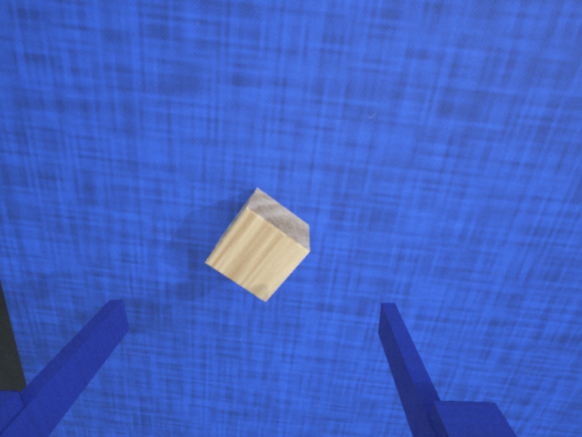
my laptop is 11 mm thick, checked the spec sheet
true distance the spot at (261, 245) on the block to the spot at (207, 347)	137 mm.
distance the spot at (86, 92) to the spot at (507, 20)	254 mm.
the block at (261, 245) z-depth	178 mm.
